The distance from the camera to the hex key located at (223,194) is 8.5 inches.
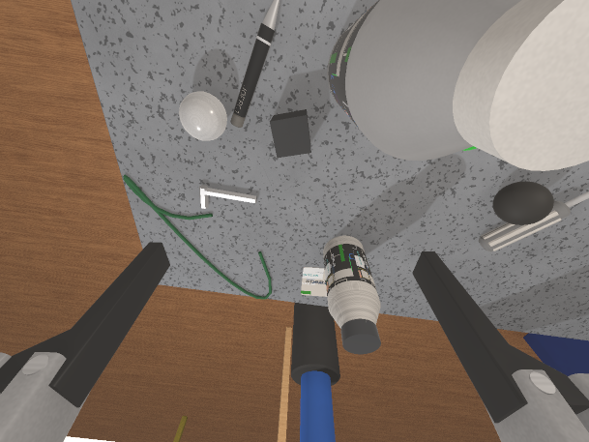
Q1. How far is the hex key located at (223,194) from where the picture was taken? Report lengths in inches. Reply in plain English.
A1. The camera is 8.5 inches from the hex key located at (223,194).

